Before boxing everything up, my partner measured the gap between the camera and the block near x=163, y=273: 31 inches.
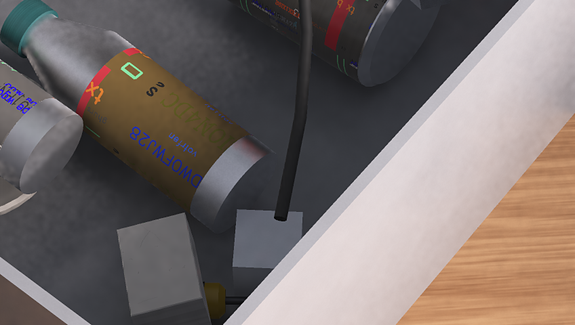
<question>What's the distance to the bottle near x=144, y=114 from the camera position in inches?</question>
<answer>33 inches</answer>
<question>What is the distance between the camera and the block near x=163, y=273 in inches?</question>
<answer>31 inches</answer>
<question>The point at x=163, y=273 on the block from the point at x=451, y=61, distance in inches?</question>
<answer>9 inches</answer>
